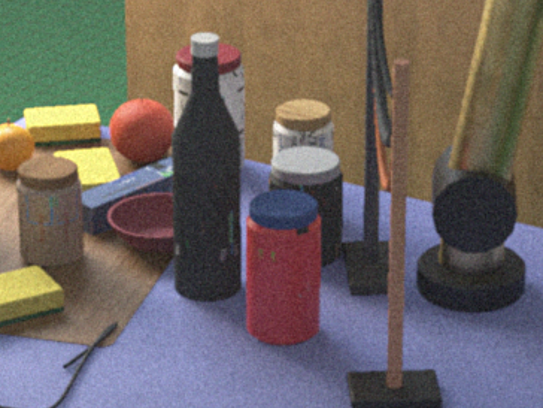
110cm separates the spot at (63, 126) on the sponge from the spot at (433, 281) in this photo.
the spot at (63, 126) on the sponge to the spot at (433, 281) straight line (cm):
110
